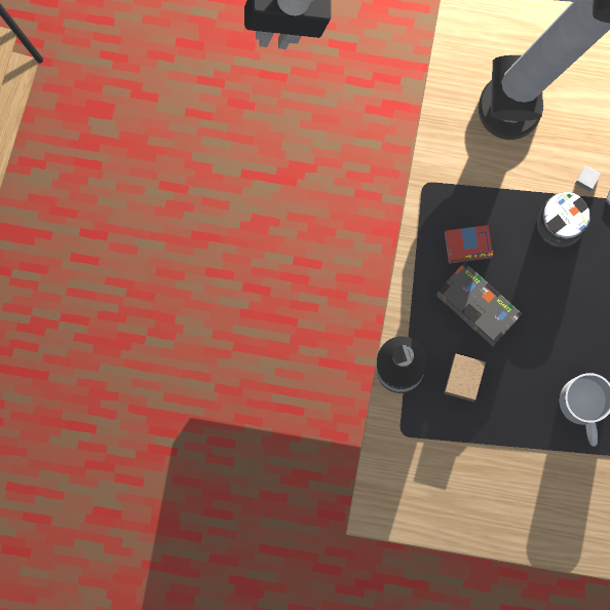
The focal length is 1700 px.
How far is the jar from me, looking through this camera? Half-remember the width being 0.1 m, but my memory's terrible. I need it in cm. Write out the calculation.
Actual span ≈ 7.8 cm
Edge pixels: (541, 208), (585, 231)
Span in the image = √((585 - 541)² + (231 - 208)²) = 50 px
Depth = focal length · actual span / span in the image = 1700 · 7.8 / 50 = 265.2 cm
